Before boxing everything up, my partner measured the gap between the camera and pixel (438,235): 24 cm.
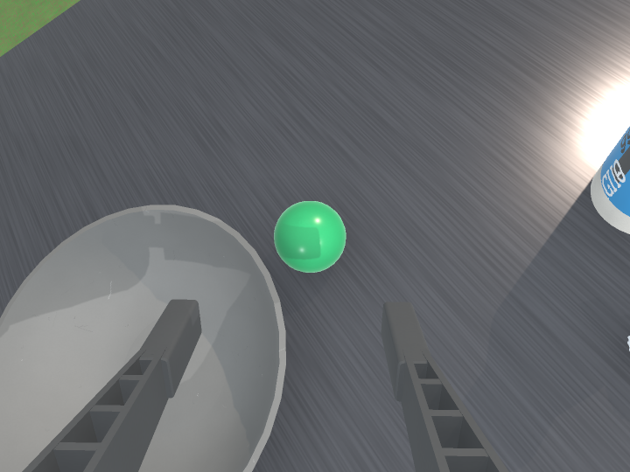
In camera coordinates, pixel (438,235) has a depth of 24 cm.
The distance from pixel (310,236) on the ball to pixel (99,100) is 25 cm.
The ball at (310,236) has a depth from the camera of 22 cm.
